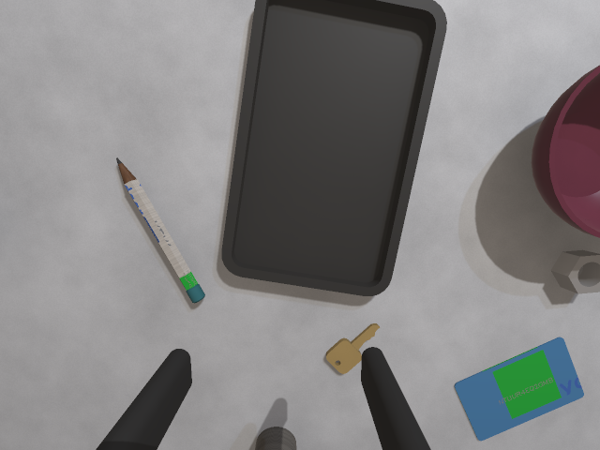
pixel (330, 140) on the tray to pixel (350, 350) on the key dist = 0.146 meters.
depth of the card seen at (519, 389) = 0.218 meters.
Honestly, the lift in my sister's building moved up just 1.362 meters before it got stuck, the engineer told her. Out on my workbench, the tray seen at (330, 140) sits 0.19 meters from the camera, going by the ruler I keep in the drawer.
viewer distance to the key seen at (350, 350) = 0.211 meters.
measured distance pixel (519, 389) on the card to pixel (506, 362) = 0.026 meters.
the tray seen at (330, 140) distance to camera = 0.19 meters.
